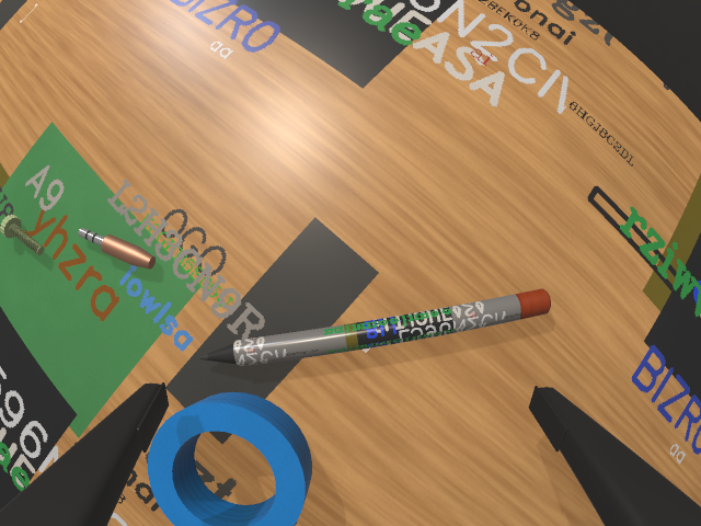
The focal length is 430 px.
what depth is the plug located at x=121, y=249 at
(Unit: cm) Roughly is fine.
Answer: 13 cm.
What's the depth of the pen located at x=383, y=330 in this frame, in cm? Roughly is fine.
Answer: 12 cm.
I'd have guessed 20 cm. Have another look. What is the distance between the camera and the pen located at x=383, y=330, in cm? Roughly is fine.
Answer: 12 cm.
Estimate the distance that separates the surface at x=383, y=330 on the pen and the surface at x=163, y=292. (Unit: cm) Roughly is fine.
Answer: 7 cm.
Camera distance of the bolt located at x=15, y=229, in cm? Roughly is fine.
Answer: 13 cm.
